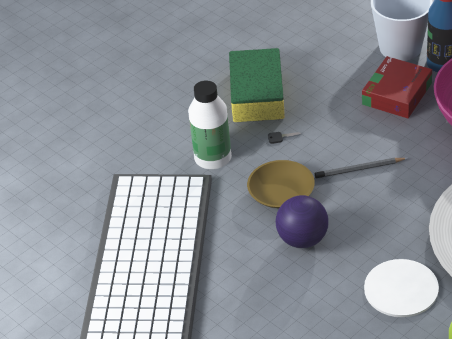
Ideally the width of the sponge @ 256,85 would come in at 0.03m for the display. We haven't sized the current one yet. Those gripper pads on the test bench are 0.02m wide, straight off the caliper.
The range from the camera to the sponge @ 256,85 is 1.87m.
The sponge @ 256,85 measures 0.07m across.
